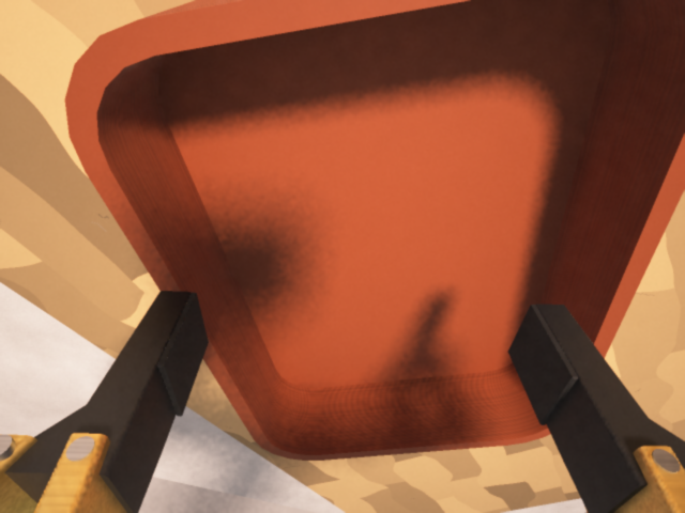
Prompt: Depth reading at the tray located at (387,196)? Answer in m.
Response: 0.151 metres.

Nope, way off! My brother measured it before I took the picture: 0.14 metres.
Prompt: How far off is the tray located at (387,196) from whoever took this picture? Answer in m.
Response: 0.14 metres.

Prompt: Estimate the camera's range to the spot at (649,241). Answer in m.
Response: 0.107 metres.

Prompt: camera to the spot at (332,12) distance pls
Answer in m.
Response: 0.072 metres.

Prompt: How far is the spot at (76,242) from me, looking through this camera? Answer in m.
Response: 0.155 metres.

